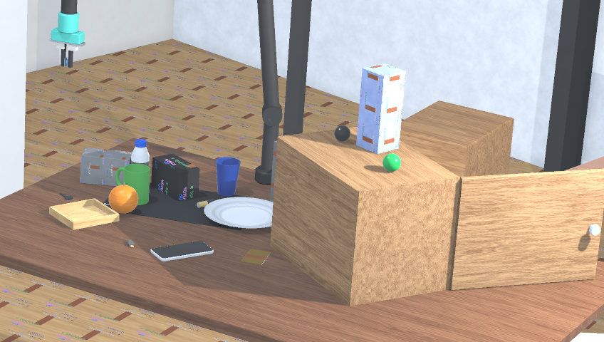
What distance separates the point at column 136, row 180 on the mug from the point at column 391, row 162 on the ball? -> 0.79 metres
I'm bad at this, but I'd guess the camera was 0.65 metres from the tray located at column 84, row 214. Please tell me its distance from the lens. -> 5.2 metres
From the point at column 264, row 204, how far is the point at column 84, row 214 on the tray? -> 0.47 metres
